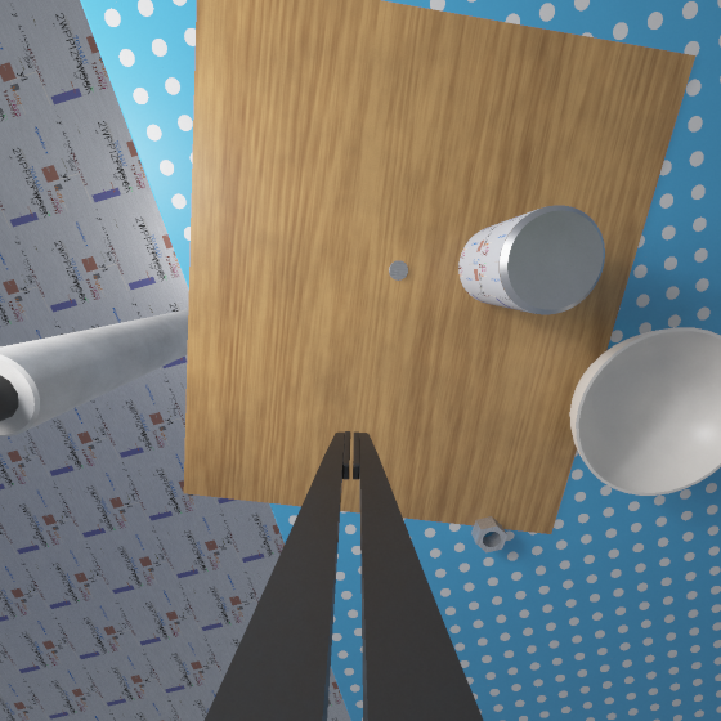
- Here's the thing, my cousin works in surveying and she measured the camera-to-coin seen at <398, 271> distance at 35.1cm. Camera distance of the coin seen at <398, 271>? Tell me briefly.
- 35.1cm.
